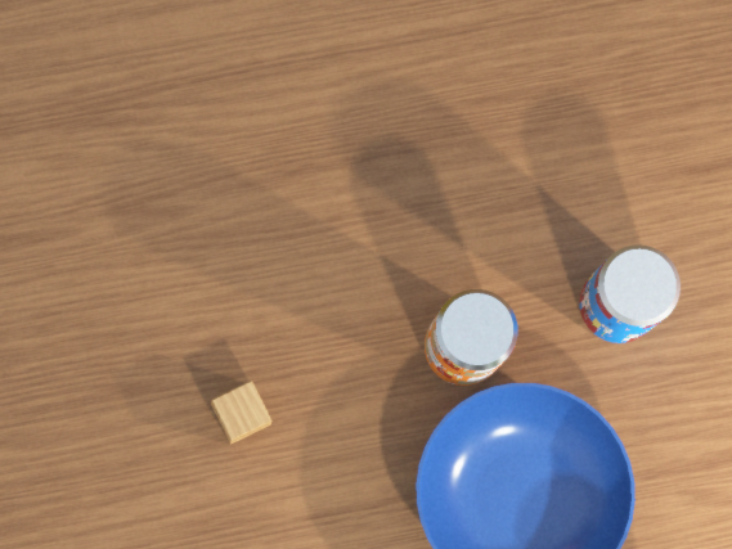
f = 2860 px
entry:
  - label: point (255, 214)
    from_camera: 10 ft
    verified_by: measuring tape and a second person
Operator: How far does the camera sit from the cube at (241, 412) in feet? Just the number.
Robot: 9.7
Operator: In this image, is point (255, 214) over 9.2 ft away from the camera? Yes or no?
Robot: yes
